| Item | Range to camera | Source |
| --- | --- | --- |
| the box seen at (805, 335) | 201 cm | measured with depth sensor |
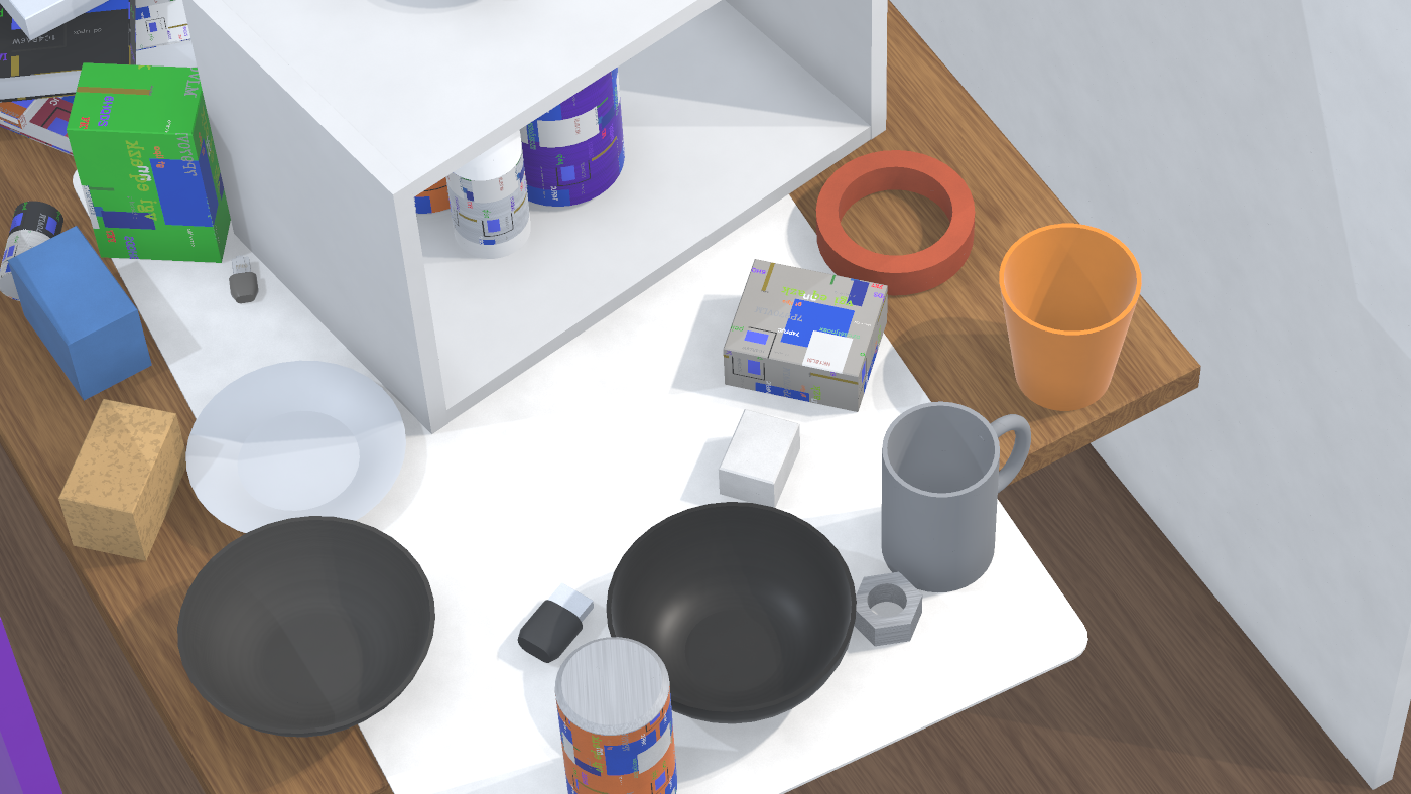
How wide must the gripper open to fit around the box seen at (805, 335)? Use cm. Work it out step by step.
Depth ≈ 201.0 cm (given)
Opposite edges: (734, 320), (877, 349)
Span in pixels = √((877 - 734)² + (349 - 320)²) = 146 px
Focal length ≈ 3630 px
Actual span = depth × span in pixels / focal length = 201.0 × 146 / 3630 = 8.1 cm
